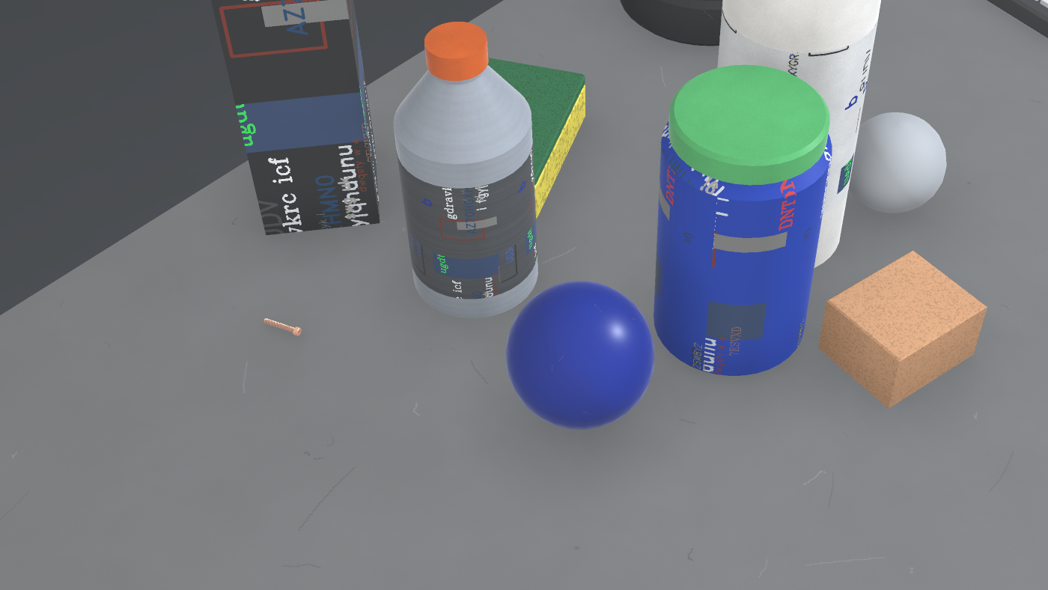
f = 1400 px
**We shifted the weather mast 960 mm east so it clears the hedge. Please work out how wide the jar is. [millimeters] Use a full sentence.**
In reality, the jar is 77 mm wide.

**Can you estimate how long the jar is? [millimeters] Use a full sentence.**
Along its longest axis, the jar measures 157 mm.

